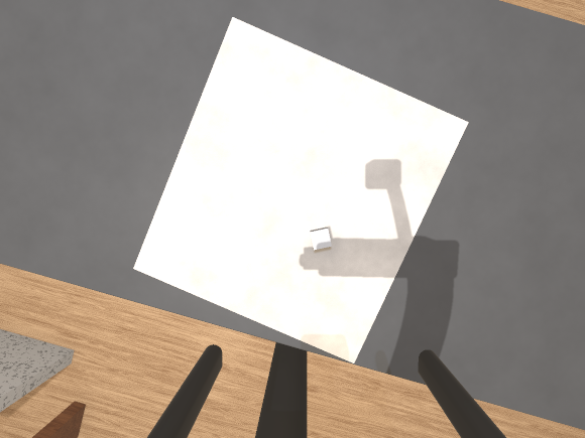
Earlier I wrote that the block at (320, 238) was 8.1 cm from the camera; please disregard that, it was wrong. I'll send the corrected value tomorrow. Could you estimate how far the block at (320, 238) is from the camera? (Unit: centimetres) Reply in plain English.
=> The block at (320, 238) is at a depth of 35.8 cm.
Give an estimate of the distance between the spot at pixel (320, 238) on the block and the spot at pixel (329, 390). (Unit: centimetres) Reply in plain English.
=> Measured in 3D, the distance from the spot at pixel (320, 238) on the block to the spot at pixel (329, 390) is 127.4 cm.
